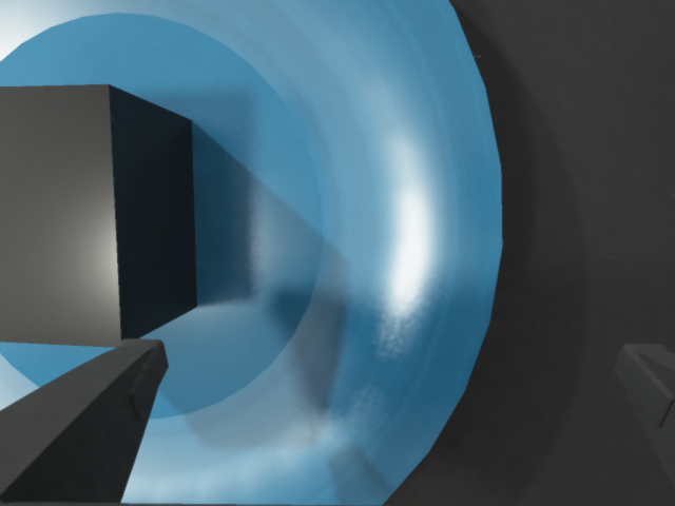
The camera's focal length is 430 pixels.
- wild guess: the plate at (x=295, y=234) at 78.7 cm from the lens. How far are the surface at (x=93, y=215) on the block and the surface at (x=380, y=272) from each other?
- 7.5 cm
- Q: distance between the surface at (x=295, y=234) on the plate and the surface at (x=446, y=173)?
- 4.9 cm
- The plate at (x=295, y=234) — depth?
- 13.5 cm
